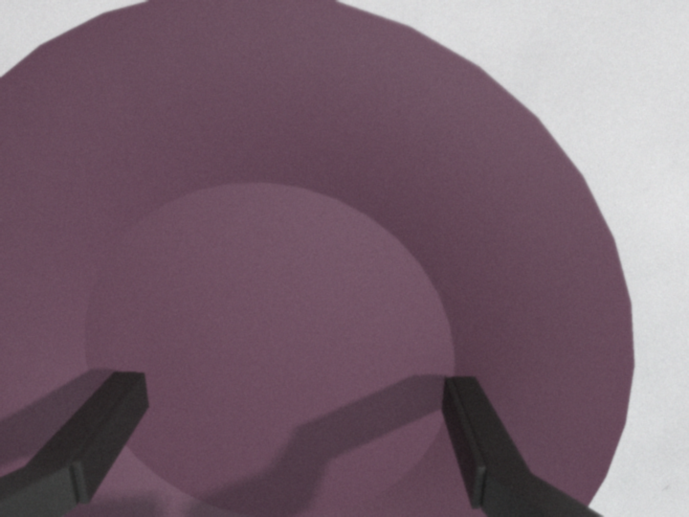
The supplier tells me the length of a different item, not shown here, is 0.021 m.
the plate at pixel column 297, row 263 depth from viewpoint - 0.11 m
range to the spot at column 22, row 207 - 0.103 m
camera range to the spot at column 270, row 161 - 0.101 m
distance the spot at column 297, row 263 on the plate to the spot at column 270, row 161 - 0.024 m
